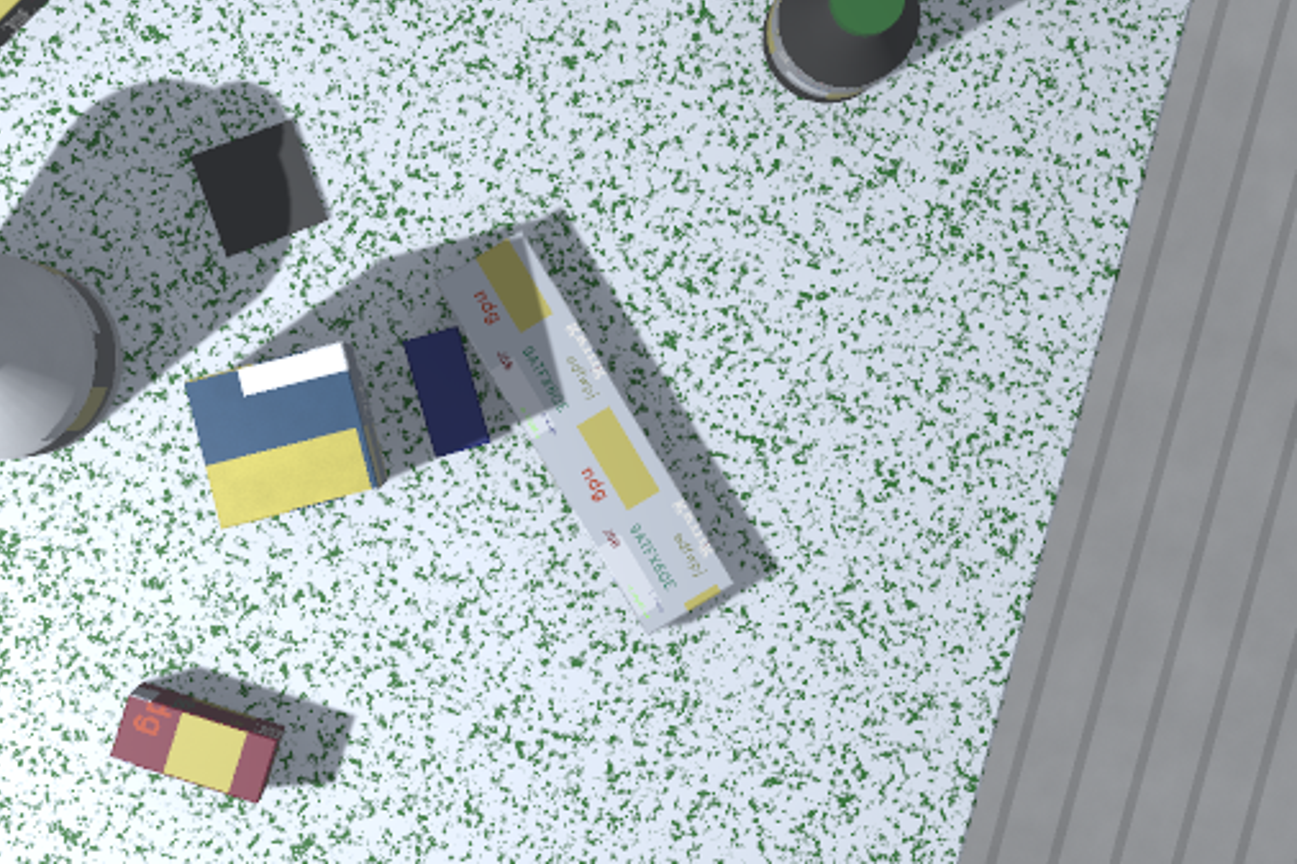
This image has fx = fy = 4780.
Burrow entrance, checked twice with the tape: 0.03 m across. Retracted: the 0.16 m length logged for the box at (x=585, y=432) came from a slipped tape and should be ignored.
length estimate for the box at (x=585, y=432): 0.18 m
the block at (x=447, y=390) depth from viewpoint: 2.16 m
